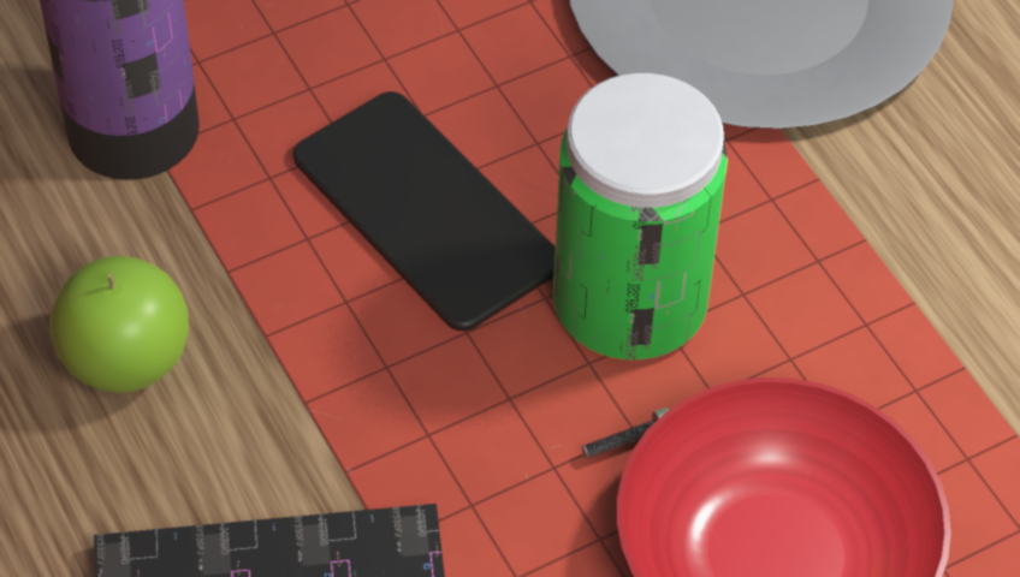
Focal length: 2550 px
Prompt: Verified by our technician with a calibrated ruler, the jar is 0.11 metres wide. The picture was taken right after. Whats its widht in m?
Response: 0.11

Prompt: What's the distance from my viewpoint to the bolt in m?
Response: 1.78

